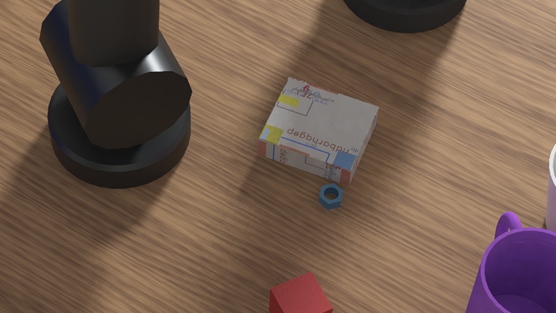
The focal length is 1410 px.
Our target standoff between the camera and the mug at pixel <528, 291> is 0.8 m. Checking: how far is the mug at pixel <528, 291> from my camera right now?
Maybe 1.178 m.
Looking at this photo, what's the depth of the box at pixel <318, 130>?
Looks like 1.248 m.
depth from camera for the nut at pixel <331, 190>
1.239 m, roughly.
